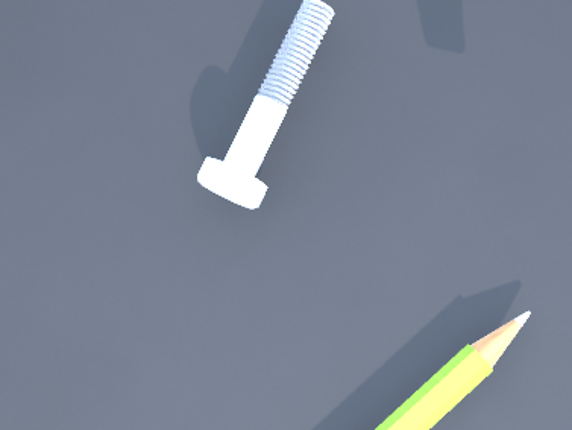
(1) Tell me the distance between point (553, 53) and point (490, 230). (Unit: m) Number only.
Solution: 0.043
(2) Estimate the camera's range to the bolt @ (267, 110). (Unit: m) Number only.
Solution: 0.213
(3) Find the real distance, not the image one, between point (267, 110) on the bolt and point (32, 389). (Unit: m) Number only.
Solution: 0.083
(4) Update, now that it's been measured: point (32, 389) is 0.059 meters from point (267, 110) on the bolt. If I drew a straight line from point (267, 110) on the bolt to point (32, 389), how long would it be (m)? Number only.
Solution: 0.059
